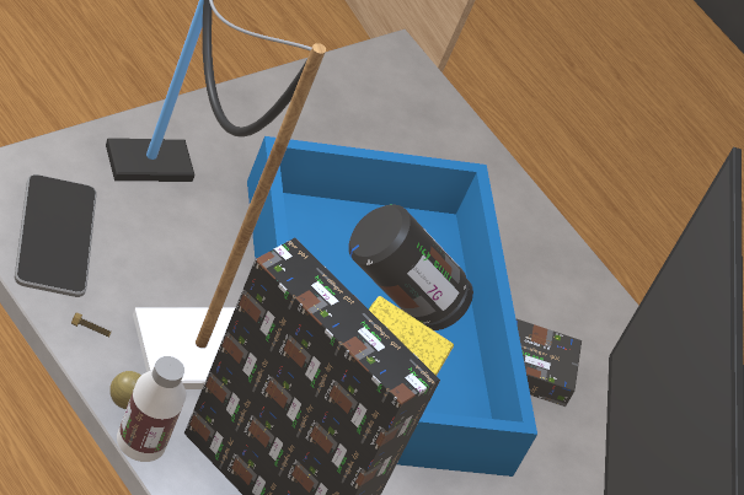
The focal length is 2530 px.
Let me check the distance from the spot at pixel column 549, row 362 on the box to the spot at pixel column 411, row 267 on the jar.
About 0.2 m
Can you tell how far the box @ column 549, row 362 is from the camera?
About 2.73 m
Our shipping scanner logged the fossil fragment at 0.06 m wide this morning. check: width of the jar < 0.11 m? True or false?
True
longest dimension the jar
About 0.15 m
